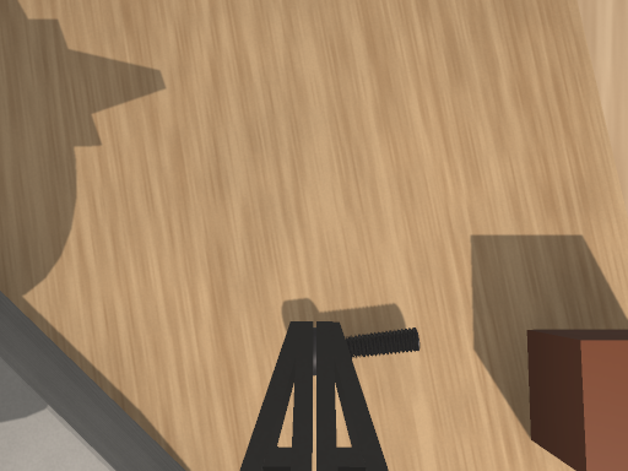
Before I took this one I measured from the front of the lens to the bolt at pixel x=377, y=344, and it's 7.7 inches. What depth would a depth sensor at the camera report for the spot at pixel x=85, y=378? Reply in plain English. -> 7.9 inches from the camera.
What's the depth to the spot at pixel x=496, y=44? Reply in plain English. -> 8.6 inches.
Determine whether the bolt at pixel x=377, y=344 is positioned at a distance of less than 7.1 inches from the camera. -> nope
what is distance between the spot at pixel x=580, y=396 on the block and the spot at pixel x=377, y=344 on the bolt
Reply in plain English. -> Straight line: 2.6 inches.
